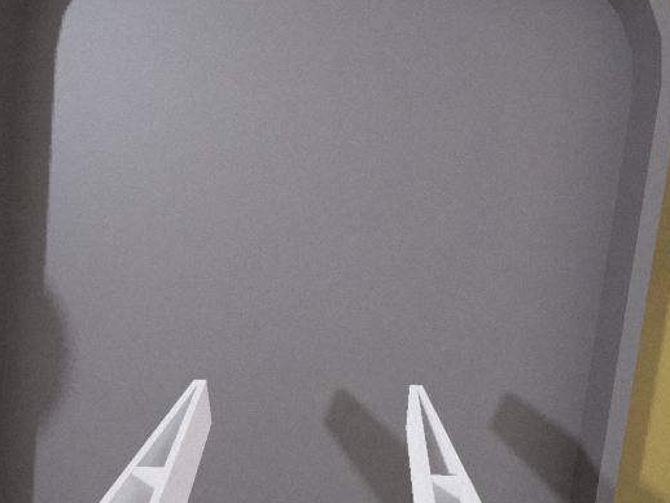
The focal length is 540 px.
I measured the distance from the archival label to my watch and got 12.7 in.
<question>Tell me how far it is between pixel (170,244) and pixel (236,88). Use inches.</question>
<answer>2.1</answer>
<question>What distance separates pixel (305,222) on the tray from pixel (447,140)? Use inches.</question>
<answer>2</answer>
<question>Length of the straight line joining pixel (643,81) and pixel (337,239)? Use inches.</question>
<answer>4</answer>
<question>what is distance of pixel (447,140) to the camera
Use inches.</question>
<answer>6.5</answer>
